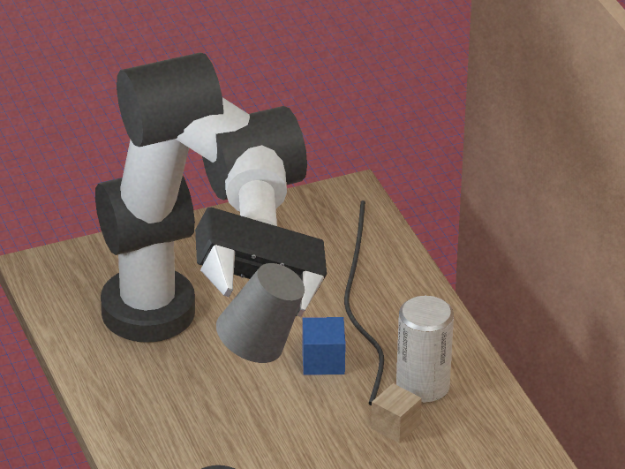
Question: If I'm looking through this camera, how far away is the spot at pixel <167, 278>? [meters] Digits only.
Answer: 3.35

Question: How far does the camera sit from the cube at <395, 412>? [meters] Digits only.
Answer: 3.21

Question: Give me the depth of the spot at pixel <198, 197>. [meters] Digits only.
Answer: 4.81

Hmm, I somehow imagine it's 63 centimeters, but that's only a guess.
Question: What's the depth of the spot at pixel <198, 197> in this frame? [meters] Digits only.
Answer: 4.81

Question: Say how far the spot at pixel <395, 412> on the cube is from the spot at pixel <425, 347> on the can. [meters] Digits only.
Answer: 0.09

